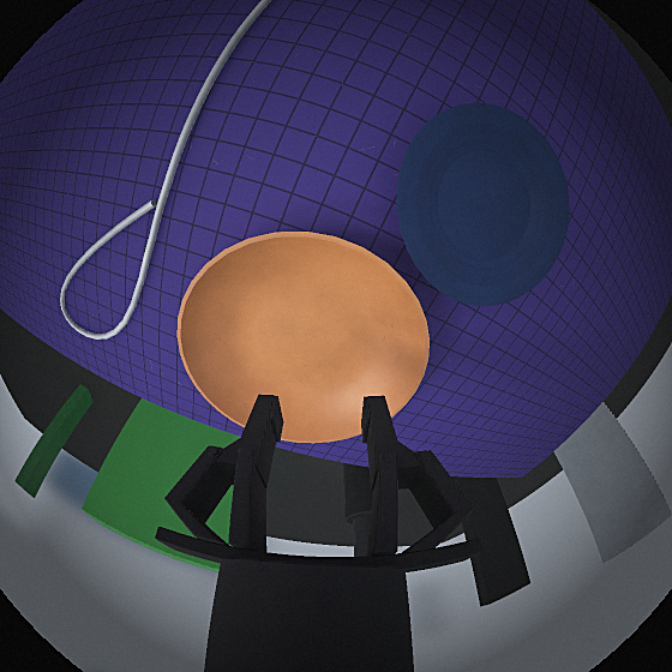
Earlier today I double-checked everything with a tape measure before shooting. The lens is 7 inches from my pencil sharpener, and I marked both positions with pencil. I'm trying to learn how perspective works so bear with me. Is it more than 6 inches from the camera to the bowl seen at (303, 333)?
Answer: yes
